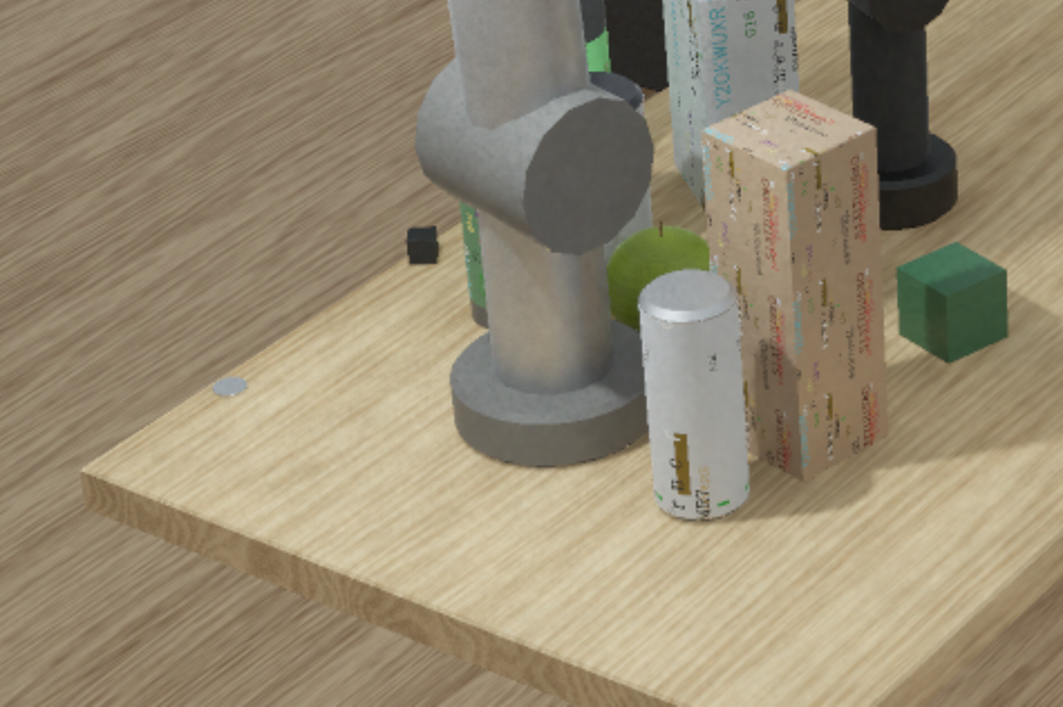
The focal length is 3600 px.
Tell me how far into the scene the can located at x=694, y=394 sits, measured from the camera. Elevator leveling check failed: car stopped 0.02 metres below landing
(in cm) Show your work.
Physical size ≈ 5.1 cm
Edges: (647, 398), (741, 392)
Apparent size = √((741 - 647)² + (398 - 392)²) = 94 px
Depth = focal length · physical size / apparent size = 3600 · 5.1 / 94 = 195.3 cm
